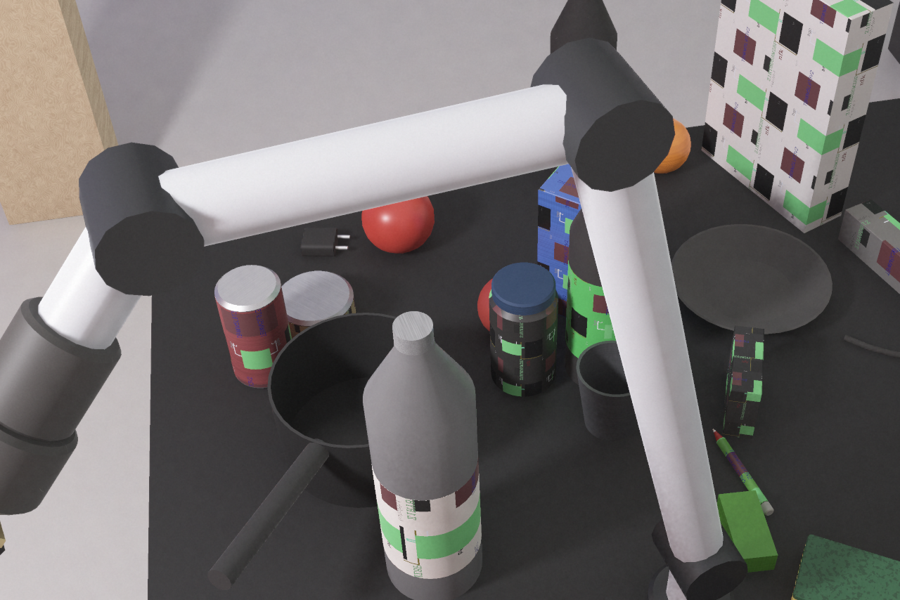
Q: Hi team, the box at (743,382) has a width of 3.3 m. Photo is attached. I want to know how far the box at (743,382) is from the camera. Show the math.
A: 3.3 m can't be right, so I'll go by the picture.
Actual size ≈ 3.3 cm
Edge pixels: (726, 381), (761, 383)
Apparent size = sqrt((761 - 726)^2 + (383 - 381)^2) = 35 px
Focal length ≈ 1200 px
Distance = focal length * actual size / apparent size = 1200 * 3.3 / 35 = 113.1 cm
